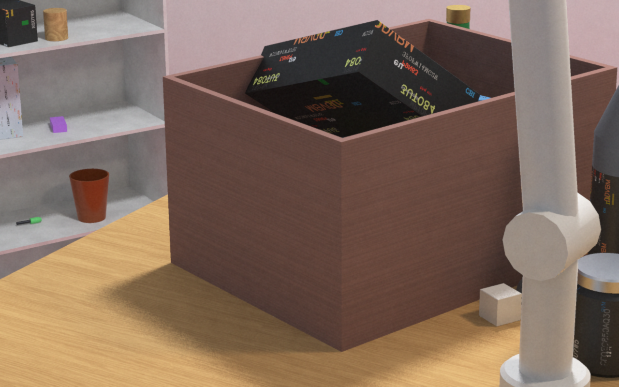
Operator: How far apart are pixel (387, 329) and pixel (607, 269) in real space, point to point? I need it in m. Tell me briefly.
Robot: 0.24 m
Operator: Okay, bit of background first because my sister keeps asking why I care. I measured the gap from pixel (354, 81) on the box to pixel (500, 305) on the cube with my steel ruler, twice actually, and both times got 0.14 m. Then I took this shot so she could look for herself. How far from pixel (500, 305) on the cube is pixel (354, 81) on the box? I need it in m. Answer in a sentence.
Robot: It comes to 0.14 m.
